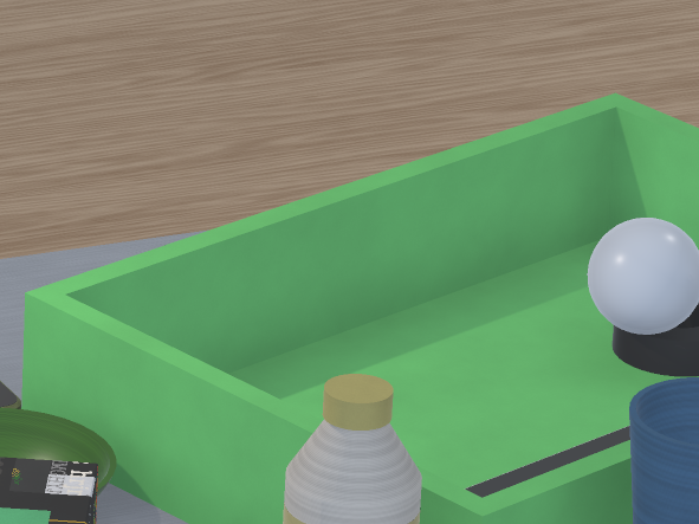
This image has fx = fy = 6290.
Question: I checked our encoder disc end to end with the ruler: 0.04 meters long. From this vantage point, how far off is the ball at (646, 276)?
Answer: 3.02 meters

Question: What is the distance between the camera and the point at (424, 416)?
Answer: 3 meters

